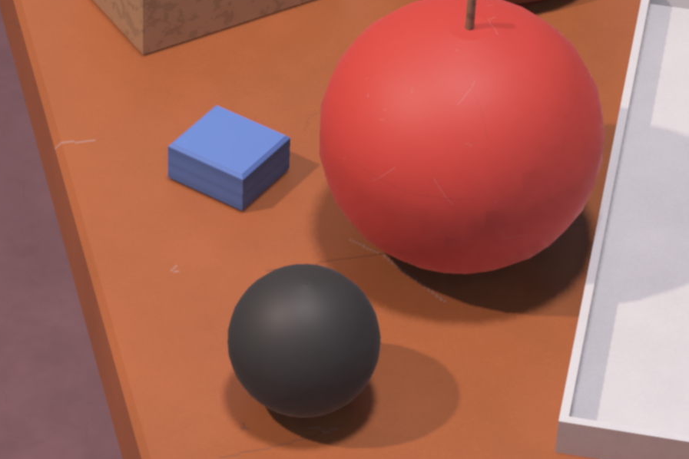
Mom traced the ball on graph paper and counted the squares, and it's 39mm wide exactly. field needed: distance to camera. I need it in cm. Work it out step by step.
True span = 3.9 cm (your figure)
Endpoints: (227, 340), (380, 340)
Span in the image = 380 − 227 = 153 px
Focal length ≈ 3050 px
Depth = focal length × true span / span in the image = 3050 × 3.9 / 153 = 77.7 cm
